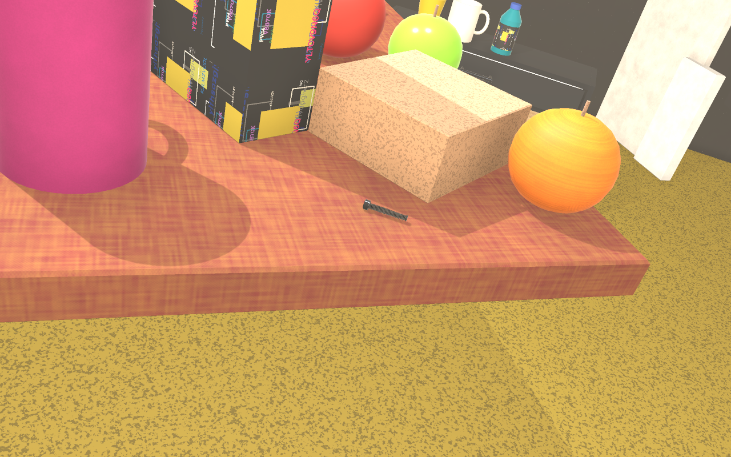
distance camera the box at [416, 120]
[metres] Approximately 0.406 metres
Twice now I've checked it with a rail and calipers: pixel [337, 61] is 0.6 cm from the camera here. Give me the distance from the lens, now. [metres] 0.6 cm can't be right. It looks like about 0.602 metres.
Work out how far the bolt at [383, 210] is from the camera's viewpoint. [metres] Approximately 0.395 metres
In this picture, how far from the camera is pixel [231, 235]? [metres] Approximately 0.347 metres
